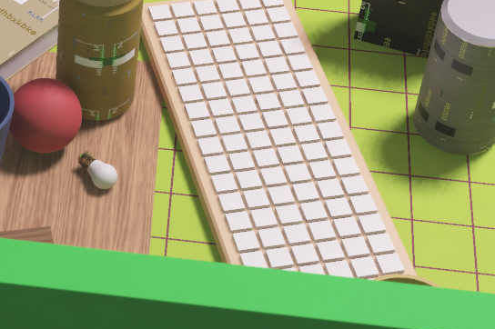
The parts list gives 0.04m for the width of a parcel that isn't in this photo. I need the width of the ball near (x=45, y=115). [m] 0.05m.
